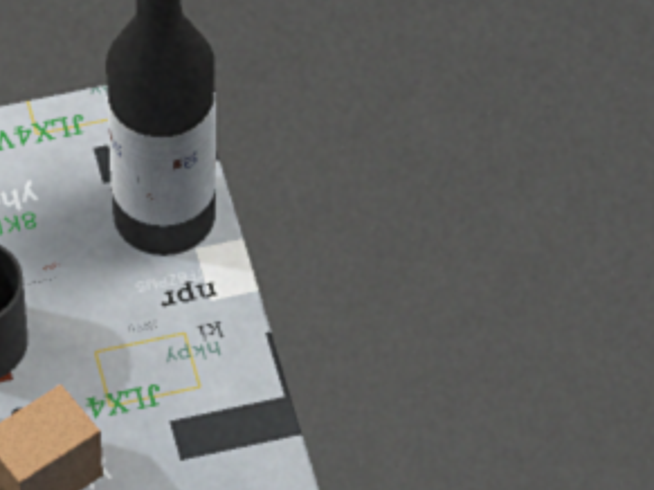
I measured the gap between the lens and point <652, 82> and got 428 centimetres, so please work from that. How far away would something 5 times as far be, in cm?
2140

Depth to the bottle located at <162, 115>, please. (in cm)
282

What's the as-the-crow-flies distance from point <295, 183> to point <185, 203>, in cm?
126

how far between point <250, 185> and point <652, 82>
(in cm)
49

